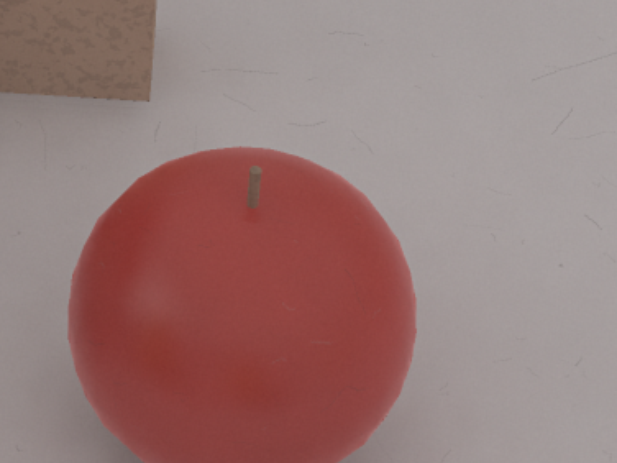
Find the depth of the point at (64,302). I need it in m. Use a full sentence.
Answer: Relative to the camera, the point at (64,302) sits at a depth of 0.573m.
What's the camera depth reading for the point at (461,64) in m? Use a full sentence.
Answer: Relative to the camera, the point at (461,64) sits at a depth of 0.648m.
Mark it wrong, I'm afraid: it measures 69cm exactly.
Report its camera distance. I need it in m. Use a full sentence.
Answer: In camera coordinates, the point at (461,64) has a depth of 0.69m.
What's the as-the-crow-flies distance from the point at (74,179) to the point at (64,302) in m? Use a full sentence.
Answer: From the point at (74,179) to the point at (64,302) it is 0.046m.
